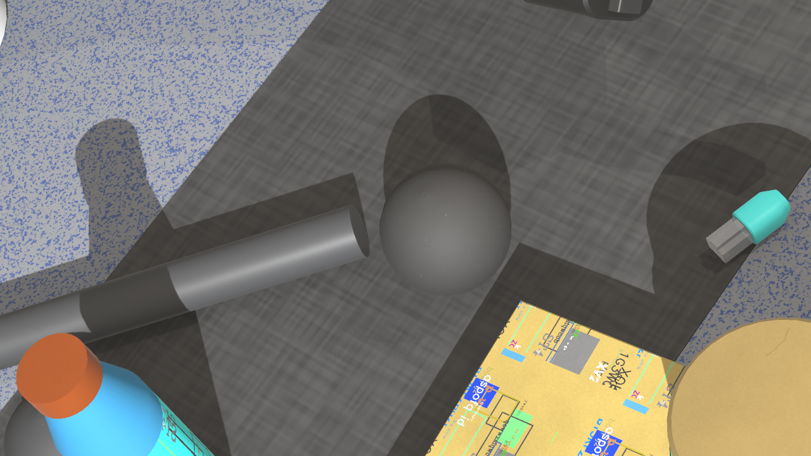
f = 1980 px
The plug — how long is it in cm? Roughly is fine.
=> 4 cm
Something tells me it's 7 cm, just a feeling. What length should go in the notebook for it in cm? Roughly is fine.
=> 4 cm
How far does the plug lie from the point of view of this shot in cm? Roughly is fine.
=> 82 cm
